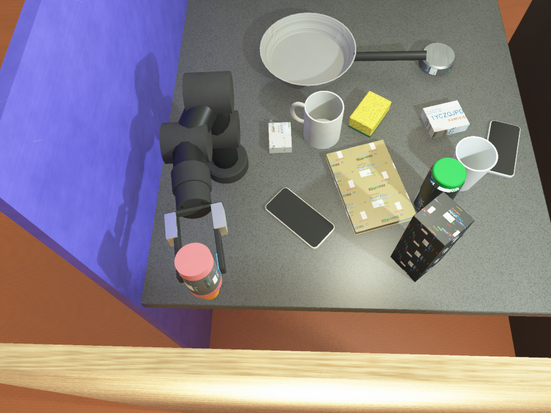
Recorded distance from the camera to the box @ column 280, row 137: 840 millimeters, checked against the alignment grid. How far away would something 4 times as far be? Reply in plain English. Going by the figure you gave, it's 3360 millimeters.
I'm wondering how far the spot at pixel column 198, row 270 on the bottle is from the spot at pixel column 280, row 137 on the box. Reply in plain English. Straight line: 398 millimeters.
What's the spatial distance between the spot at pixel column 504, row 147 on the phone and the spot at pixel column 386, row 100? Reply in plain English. It comes to 223 millimeters.
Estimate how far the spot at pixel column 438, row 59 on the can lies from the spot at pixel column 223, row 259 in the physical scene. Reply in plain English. I get 610 millimeters.
